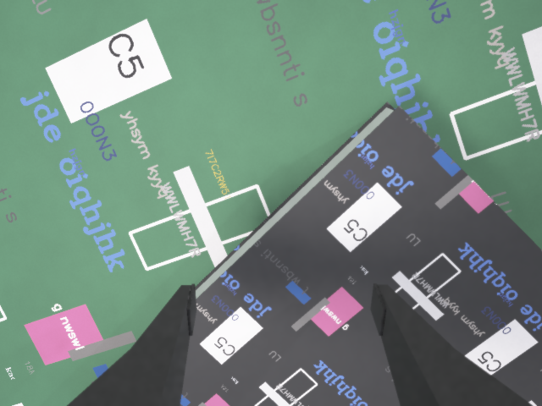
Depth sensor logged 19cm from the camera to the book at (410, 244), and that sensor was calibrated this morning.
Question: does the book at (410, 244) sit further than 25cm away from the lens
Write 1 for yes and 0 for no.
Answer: 0

